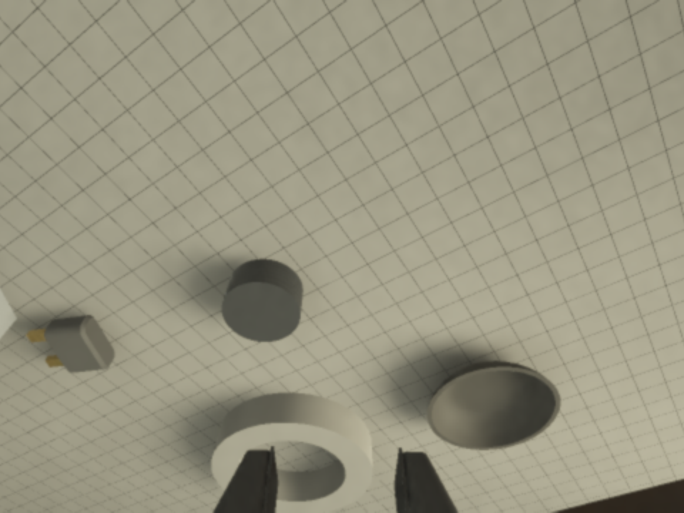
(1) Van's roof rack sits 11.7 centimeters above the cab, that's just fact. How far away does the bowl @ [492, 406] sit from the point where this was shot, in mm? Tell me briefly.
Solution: About 320 mm.
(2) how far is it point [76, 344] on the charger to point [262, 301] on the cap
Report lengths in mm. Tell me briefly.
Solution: Roughly 120 mm in a straight line.
